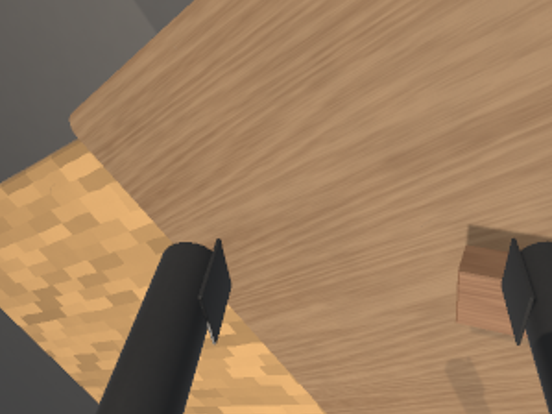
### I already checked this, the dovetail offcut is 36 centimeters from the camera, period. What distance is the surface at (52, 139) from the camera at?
181 centimeters

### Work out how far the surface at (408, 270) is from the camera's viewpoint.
27.9 centimeters

